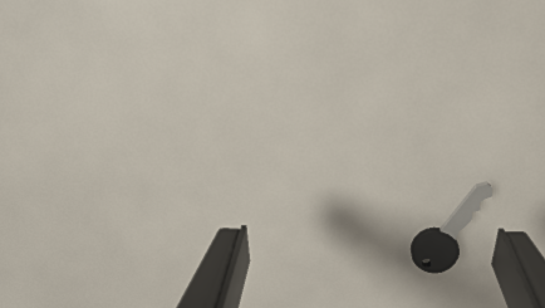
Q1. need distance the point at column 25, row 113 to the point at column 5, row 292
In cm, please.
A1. 8.4 cm

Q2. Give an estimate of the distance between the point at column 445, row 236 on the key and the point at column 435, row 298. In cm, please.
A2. 3.2 cm

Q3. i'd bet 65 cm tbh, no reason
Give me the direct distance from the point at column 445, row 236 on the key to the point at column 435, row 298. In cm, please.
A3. 3.2 cm

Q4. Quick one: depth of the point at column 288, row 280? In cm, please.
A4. 20.3 cm

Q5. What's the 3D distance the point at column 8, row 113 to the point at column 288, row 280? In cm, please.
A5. 12.5 cm

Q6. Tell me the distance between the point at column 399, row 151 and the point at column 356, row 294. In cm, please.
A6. 6.7 cm

